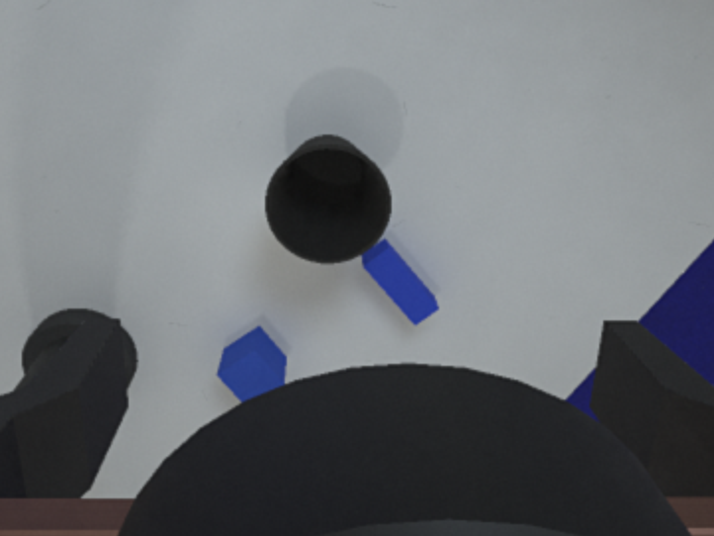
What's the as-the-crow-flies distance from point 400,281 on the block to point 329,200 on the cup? 8.3cm
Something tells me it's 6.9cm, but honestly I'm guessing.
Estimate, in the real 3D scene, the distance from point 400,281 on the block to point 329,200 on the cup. 8.3cm
